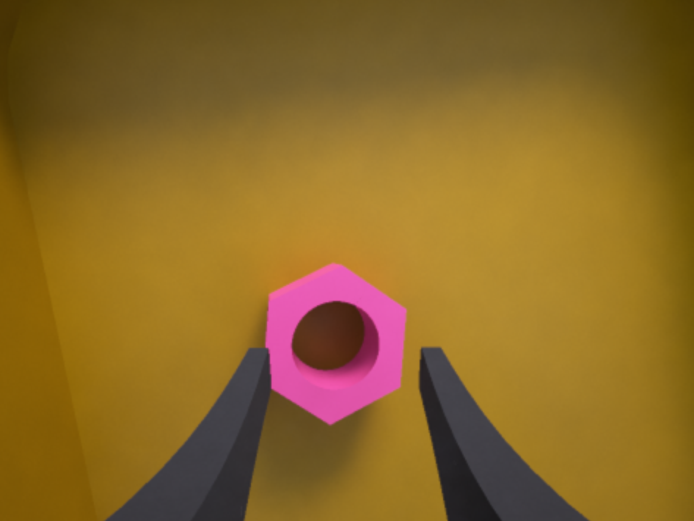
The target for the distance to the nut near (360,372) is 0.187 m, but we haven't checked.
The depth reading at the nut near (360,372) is 0.134 m.
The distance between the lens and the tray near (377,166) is 0.148 m.
